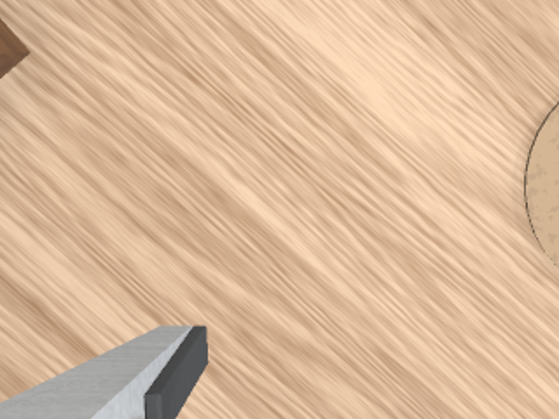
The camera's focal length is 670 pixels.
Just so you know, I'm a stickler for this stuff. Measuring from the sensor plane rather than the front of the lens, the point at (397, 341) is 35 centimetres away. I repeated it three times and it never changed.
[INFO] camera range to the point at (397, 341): 35 centimetres
